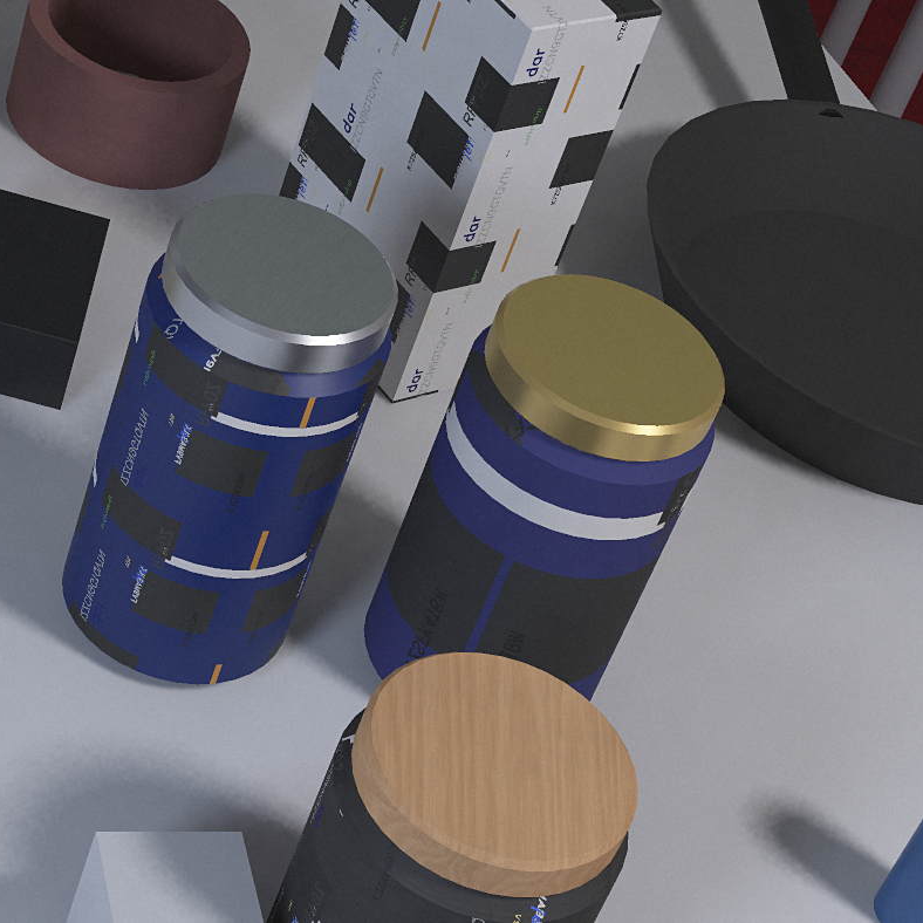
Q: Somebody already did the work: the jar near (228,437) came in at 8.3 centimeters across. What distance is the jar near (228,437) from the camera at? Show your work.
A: Actual span ~ 8.3 cm (given)
Edges: (112, 401), (342, 477)
Span in the image = sqrt((342 - 112)**2 + (477 - 401)**2) = 242 px
Focal length ~ 2740 px
Depth = focal length * actual span / span in the image = 2740 * 8.3 / 242 = 94.0 cm
